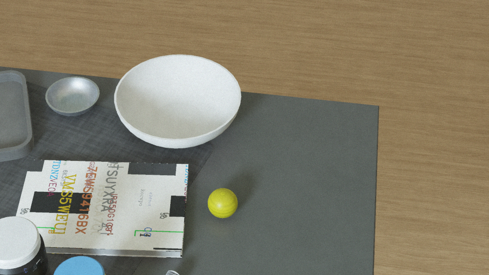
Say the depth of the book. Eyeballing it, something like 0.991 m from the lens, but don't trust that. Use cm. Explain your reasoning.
True size ≈ 22.2 cm
Opposite edges: (18, 205), (184, 211)
Apparent size = sqrt((184 - 18)^2 + (211 - 205)^2) = 166 px
Focal length ≈ 840 px
Depth = focal length * true size / apparent size = 840 * 22.2 / 166 = 112.3 cm
